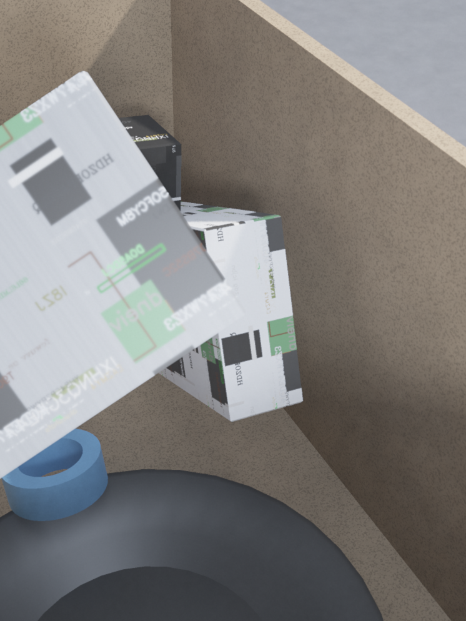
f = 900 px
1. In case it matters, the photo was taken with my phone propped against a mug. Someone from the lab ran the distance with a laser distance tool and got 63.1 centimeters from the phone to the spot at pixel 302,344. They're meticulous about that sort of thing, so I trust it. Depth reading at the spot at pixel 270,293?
That's 51.8 centimeters.
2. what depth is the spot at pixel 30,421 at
28.1 centimeters from the camera.
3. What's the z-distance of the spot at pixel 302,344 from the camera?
The camera is 63.1 centimeters from the spot at pixel 302,344.
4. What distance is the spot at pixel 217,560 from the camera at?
The depth is 58 centimeters.
